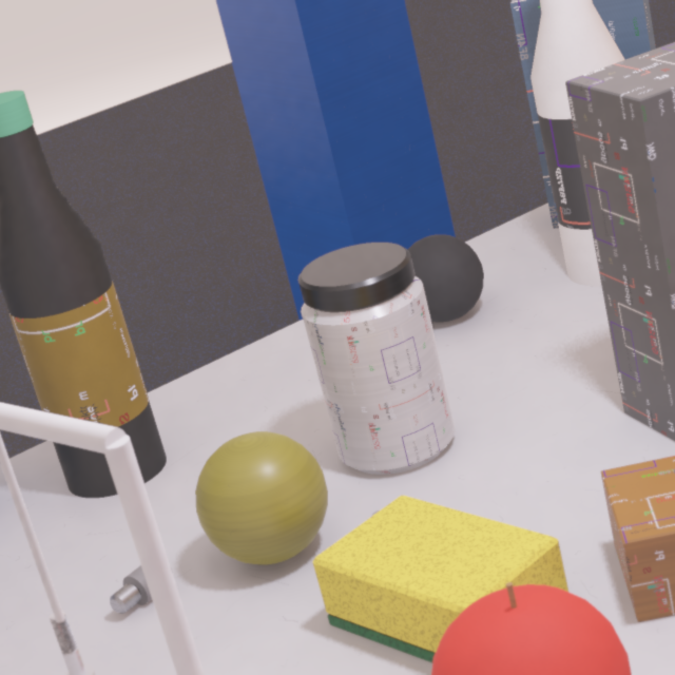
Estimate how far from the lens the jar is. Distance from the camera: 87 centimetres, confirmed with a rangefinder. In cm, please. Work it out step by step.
Depth = 87.0 cm (given)
Answer: 87.0 cm
